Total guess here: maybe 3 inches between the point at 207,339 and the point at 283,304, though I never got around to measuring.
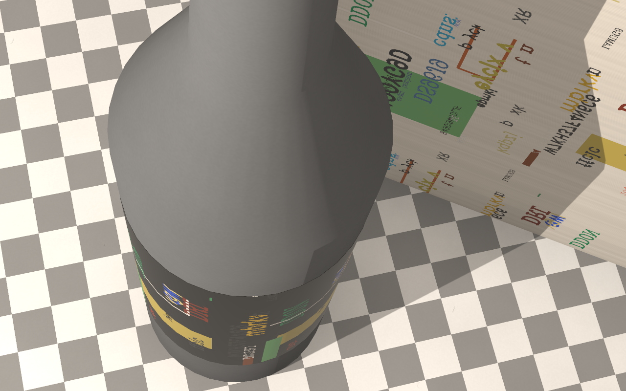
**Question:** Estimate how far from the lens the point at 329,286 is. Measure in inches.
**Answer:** 13.7

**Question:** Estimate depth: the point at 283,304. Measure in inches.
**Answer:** 12.9

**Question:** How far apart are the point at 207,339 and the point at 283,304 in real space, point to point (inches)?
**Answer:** 2.3

